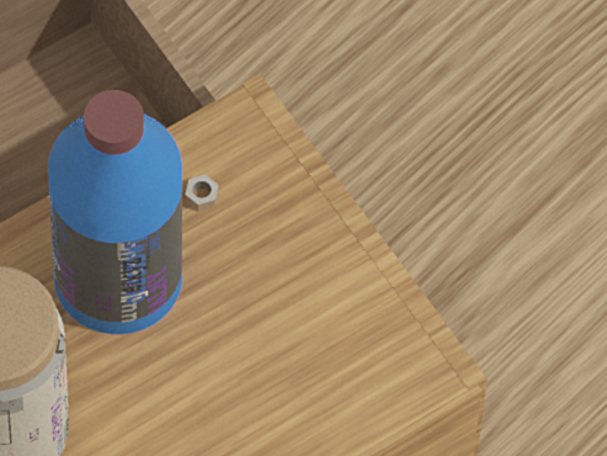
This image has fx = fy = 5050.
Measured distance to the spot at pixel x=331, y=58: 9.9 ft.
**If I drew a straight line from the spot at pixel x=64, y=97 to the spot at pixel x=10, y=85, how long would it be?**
0.1 ft

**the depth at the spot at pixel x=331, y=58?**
9.9 ft

